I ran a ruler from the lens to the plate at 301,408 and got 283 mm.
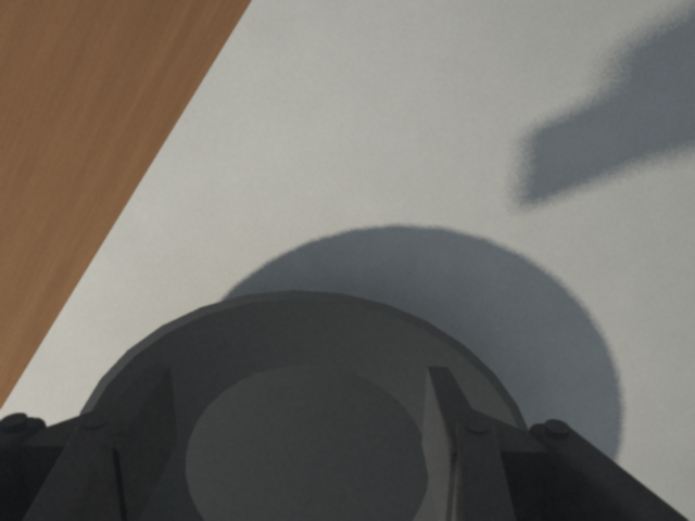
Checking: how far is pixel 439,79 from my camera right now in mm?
241 mm
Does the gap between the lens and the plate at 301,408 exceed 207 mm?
Yes
